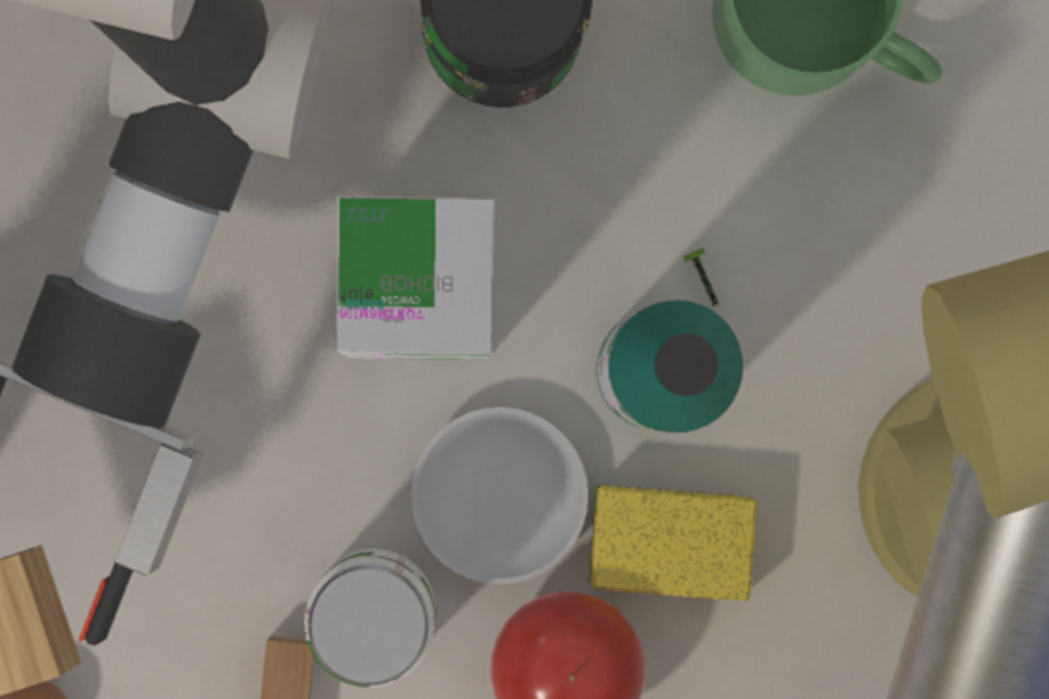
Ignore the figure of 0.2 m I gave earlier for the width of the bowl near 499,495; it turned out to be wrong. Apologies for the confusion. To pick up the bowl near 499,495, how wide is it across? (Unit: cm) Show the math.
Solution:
Distance from the camera ≈ 149.5 cm
Edges: (412, 496), (587, 496)
Apparent size = 587 − 412 = 175 px
Focal length ≈ 2760 px
Physical size = distance from the camera × apparent size ÷ focal length = 149.5 × 175 ÷ 2760 = 9.5 cm
